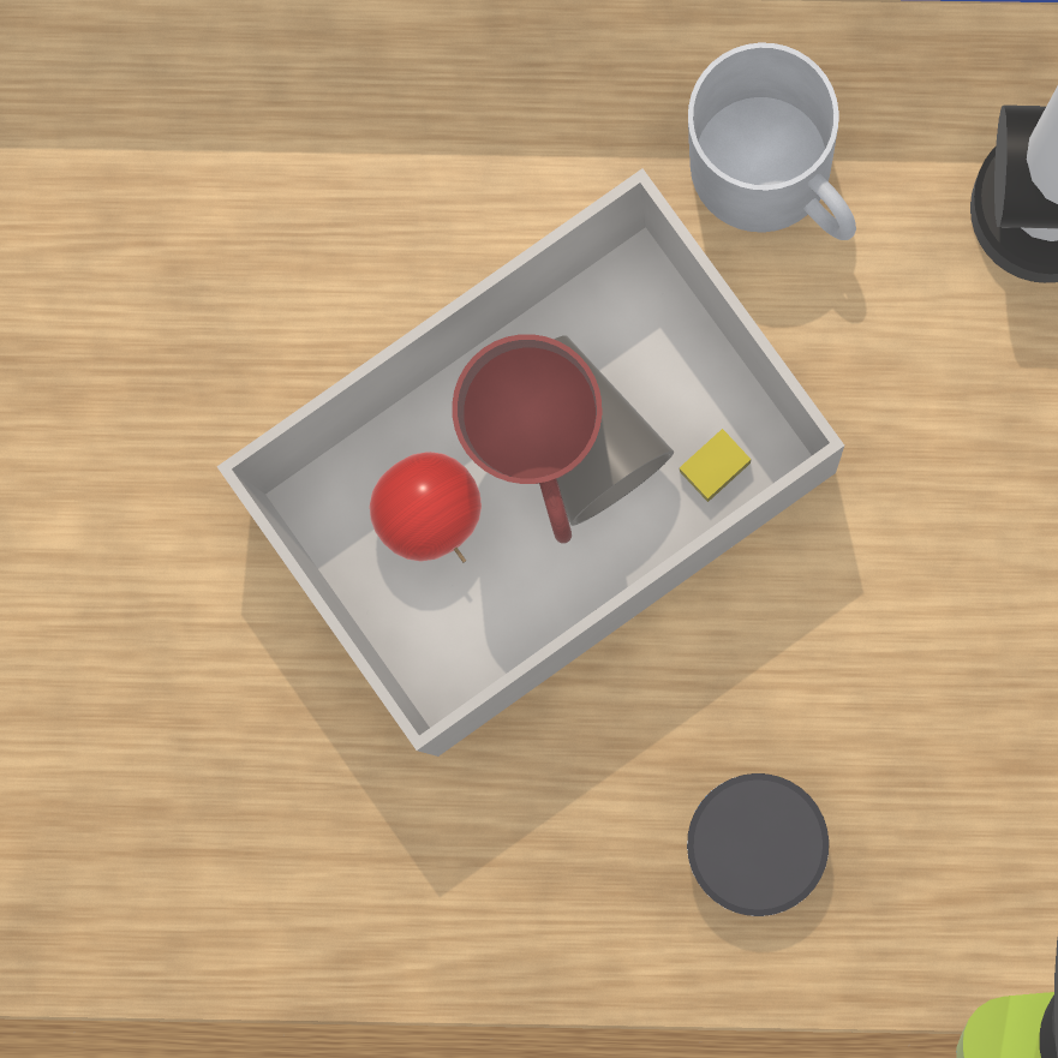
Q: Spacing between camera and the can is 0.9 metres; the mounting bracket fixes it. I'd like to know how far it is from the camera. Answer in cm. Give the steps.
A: Depth = 90.0 cm (from the question)
Answer: 90.0 cm
